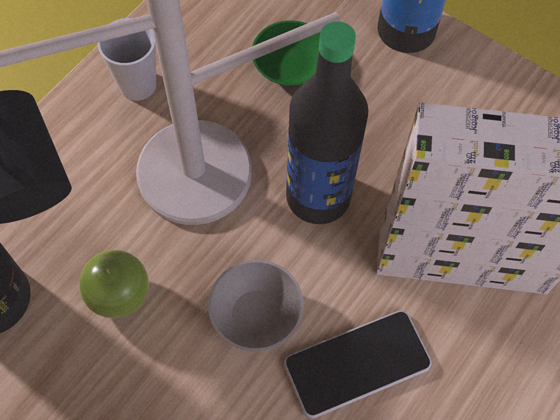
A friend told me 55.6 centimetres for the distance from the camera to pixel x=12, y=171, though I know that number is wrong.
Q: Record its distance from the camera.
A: ~73.4 centimetres.
